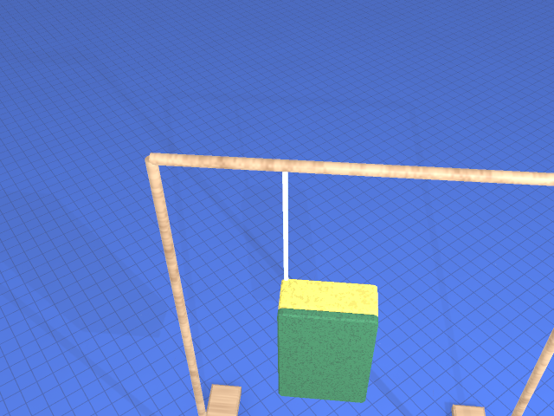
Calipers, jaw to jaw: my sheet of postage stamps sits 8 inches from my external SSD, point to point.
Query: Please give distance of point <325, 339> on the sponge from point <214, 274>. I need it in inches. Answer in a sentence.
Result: Taking depth into account, point <325, 339> on the sponge and point <214, 274> are 15 inches apart.
